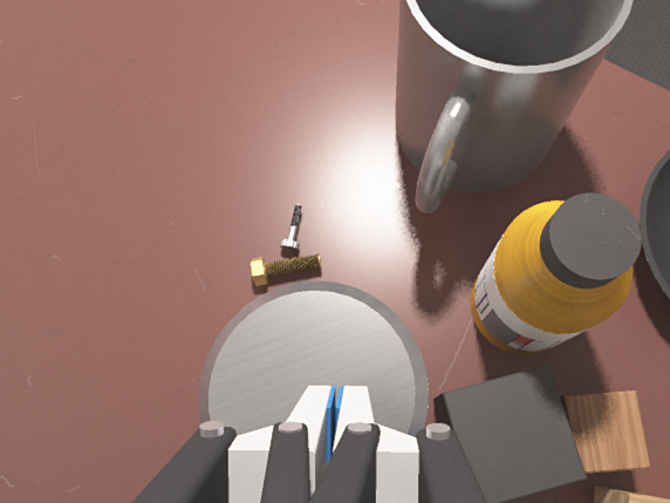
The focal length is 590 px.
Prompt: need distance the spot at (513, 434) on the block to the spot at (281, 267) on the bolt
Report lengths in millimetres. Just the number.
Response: 134

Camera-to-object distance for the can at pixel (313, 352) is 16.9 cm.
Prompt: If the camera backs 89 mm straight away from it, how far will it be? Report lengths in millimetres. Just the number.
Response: 258

